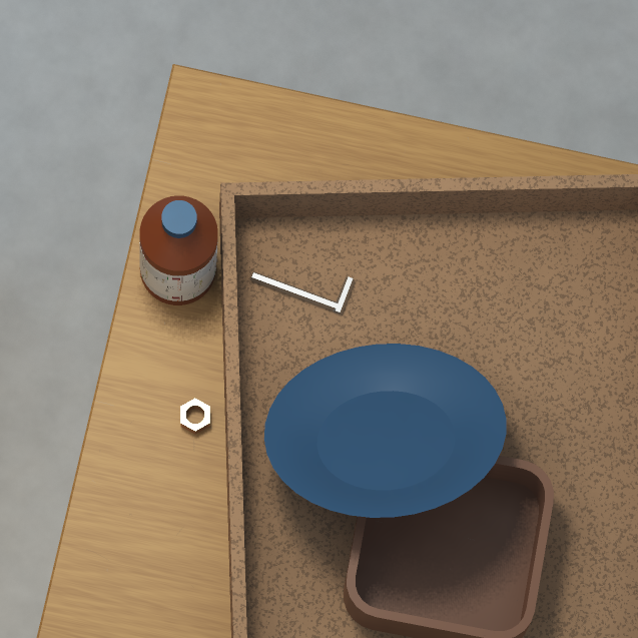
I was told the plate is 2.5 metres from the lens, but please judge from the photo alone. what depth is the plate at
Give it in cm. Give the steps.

True size ≈ 20.7 cm
Edges: (264, 430), (505, 430)
Size in the image = 505 - 264 = 241 px
Focal length ≈ 4000 px
Depth = focal length × true size / size in the image = 4000 × 20.7 / 241 = 343.6 cm
